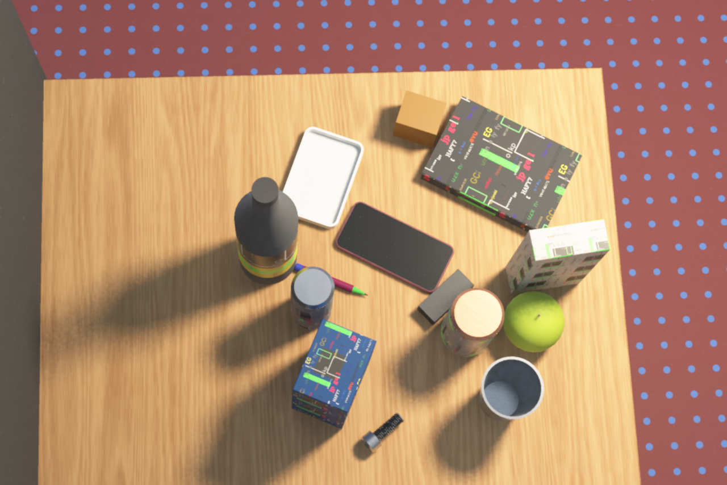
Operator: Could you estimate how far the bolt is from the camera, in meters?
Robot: 1.75
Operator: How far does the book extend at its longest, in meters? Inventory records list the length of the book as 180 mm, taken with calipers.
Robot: 0.18
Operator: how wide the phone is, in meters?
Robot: 0.07
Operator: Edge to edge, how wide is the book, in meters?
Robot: 0.13
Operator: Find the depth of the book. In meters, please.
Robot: 1.85
